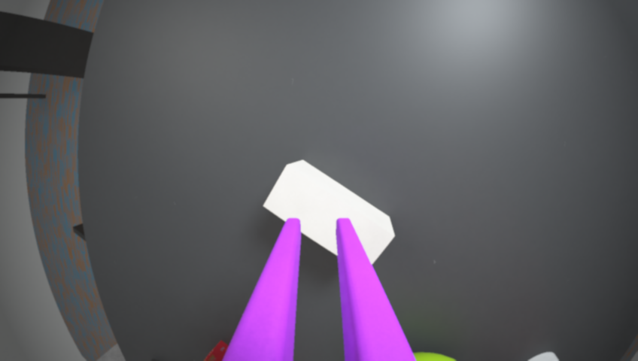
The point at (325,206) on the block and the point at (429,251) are 10 centimetres apart.
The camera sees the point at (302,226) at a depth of 15 centimetres.
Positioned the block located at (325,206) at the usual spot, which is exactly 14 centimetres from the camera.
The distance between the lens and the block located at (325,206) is 14 centimetres.
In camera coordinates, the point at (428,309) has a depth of 18 centimetres.
